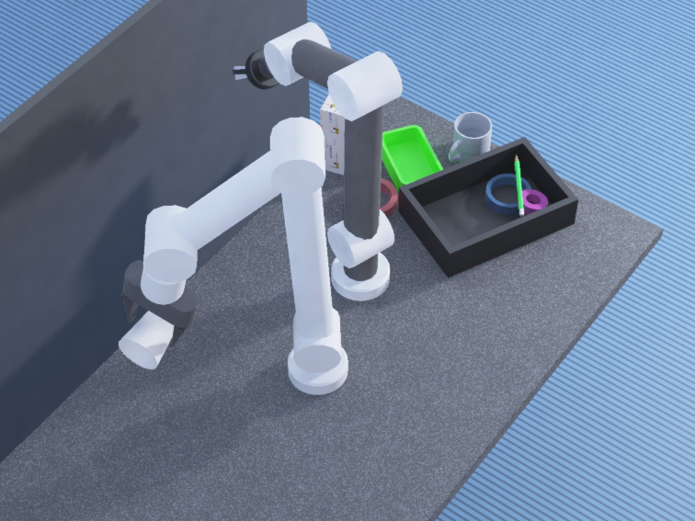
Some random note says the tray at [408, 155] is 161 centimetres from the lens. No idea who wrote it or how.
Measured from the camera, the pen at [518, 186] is 317 centimetres away.
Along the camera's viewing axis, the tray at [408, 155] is 332 centimetres out.
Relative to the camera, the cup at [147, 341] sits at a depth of 281 centimetres.
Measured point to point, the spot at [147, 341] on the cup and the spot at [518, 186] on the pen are 85 centimetres apart.
